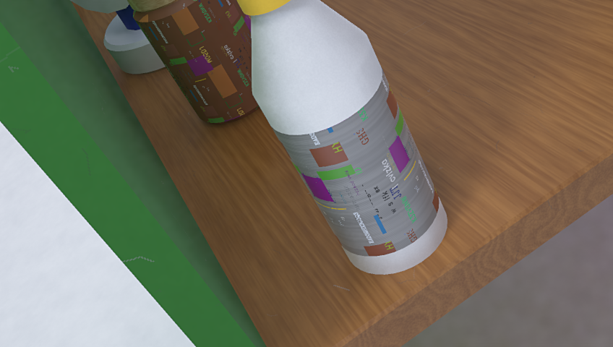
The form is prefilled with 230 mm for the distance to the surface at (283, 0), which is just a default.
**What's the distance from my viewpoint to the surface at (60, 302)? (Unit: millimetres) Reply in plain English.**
Its depth is about 1558 mm.

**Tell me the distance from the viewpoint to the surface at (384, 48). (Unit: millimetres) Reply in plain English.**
Around 556 mm.

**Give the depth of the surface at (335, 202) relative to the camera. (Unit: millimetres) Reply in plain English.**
Roughly 360 mm from the viewpoint.

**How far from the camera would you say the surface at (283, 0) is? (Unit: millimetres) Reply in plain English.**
306 mm, roughly.

